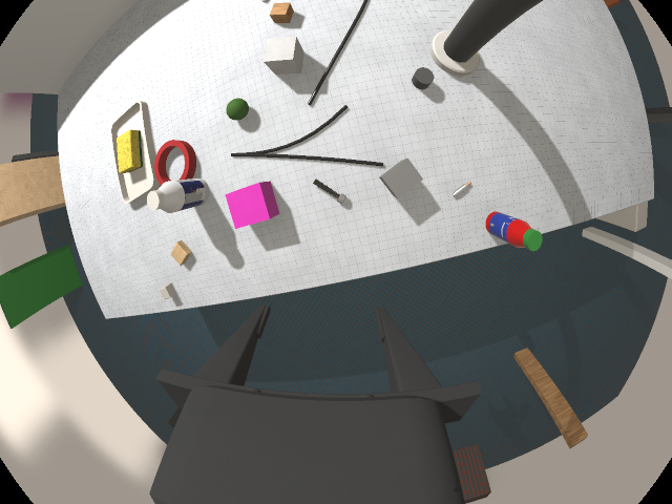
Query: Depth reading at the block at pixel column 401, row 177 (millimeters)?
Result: 332 millimetres.
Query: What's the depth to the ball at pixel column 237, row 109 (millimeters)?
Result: Somewhere near 331 millimetres.
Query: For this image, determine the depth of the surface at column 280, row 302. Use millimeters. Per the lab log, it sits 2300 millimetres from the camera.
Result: 2300 millimetres, going by the figure you gave.
